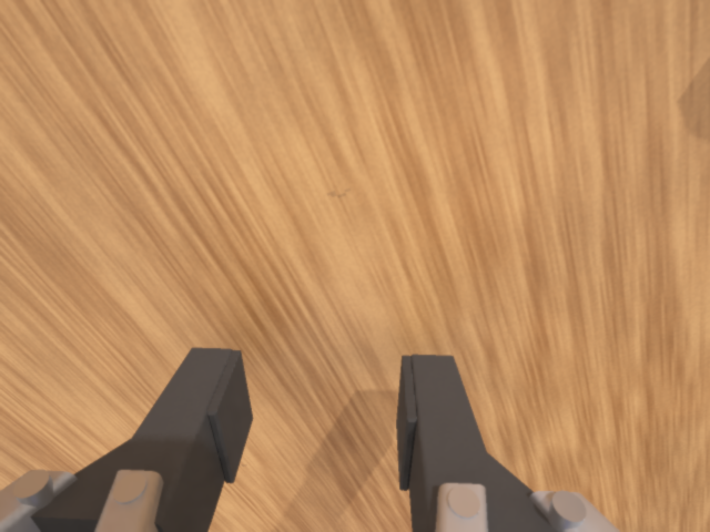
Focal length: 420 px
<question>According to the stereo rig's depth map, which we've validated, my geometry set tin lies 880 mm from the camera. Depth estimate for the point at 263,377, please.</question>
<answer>about 114 mm</answer>
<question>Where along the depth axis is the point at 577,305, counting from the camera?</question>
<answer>about 97 mm</answer>
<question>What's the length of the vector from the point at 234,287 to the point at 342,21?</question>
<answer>about 60 mm</answer>
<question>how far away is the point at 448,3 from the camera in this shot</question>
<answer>about 67 mm</answer>
